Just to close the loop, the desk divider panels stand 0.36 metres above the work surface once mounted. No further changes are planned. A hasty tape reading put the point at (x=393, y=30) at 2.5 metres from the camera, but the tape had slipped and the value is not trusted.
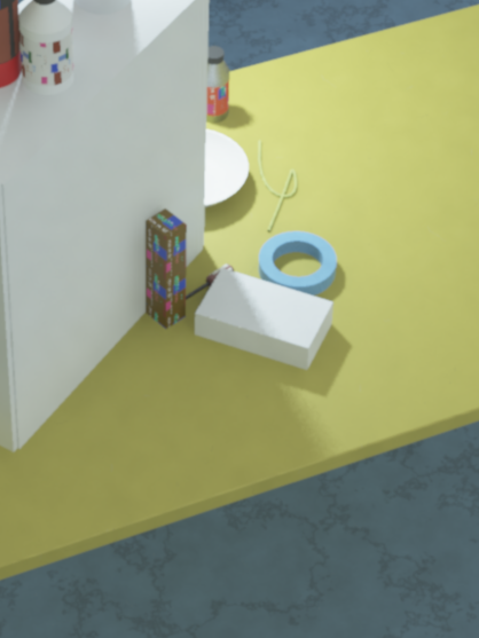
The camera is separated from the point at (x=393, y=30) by 4.03 metres.
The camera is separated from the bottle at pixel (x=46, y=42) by 3.08 metres.
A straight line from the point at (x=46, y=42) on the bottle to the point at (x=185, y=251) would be 0.49 metres long.
